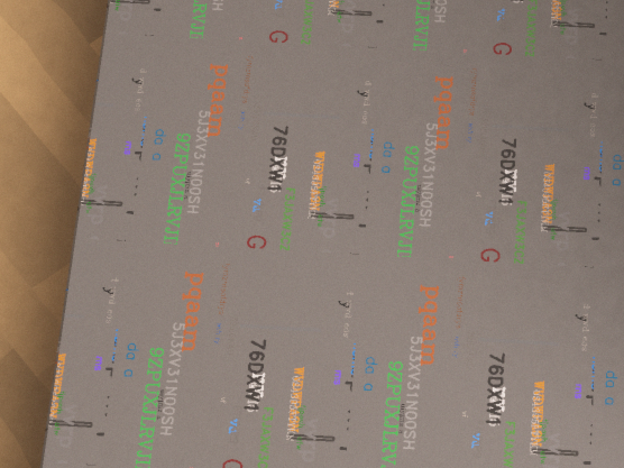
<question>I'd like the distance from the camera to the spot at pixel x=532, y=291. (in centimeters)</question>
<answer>54.1</answer>
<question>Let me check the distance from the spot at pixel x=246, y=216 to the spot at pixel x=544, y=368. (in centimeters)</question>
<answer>9.1</answer>
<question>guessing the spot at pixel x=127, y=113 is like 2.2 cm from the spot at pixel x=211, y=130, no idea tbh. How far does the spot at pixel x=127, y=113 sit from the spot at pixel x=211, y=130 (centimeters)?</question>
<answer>2.4</answer>
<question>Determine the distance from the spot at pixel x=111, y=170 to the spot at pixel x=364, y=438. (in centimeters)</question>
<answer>10.3</answer>
